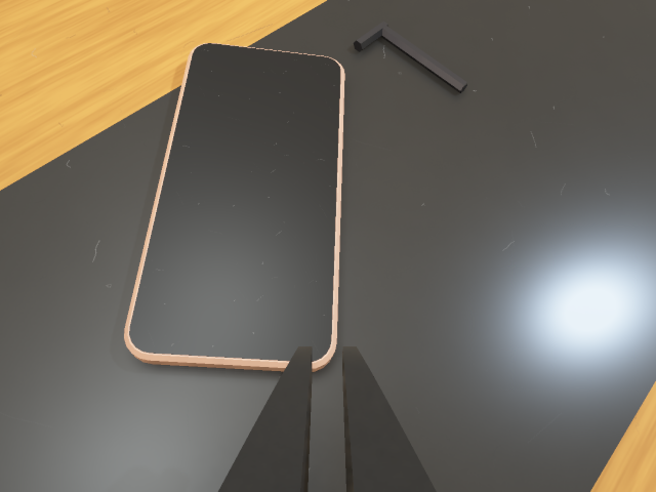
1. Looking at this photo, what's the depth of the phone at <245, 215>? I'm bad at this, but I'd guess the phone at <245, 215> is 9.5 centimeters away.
18.7 centimeters.
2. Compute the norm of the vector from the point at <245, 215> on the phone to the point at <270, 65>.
7.9 centimeters.
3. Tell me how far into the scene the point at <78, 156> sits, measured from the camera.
20 centimeters.
